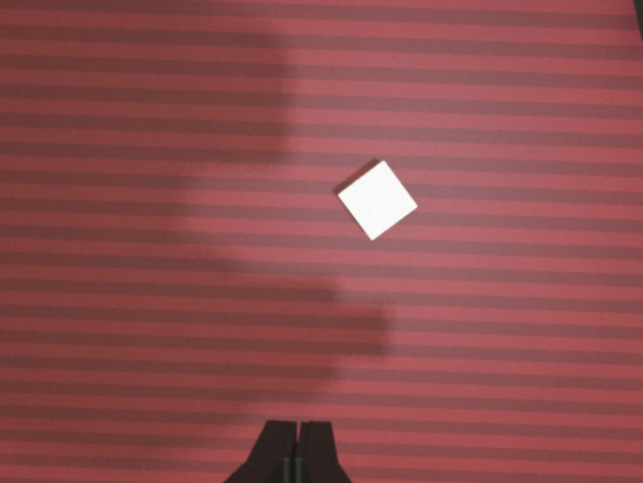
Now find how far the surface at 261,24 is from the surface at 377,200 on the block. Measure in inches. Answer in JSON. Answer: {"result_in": 3.8}
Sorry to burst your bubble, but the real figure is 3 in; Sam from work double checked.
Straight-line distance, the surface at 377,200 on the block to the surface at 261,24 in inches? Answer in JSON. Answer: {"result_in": 3}
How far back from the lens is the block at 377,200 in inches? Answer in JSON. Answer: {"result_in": 7.4}
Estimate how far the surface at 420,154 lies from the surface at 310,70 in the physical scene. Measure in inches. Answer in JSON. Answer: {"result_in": 2}
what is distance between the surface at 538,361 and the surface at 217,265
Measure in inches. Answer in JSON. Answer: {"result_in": 5.1}
